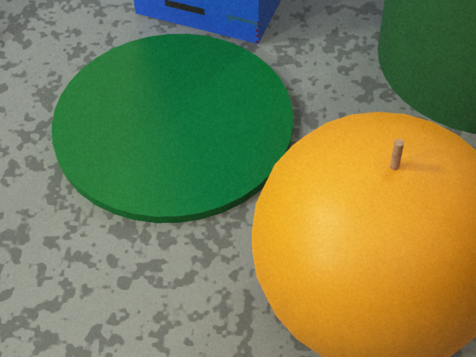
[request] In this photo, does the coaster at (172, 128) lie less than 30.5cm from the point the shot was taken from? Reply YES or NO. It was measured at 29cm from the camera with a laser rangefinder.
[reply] YES.
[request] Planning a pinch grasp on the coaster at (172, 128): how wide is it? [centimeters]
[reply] 8cm
